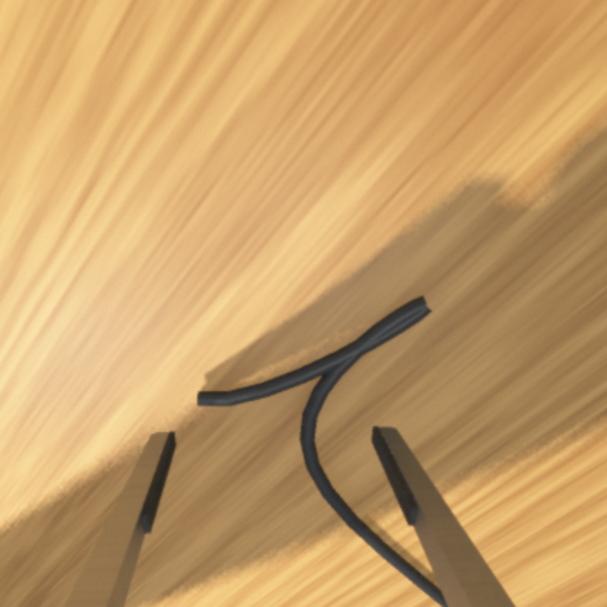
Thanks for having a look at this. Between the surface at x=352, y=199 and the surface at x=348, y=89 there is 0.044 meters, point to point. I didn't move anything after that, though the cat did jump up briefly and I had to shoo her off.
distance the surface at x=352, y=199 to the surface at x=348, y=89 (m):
0.044
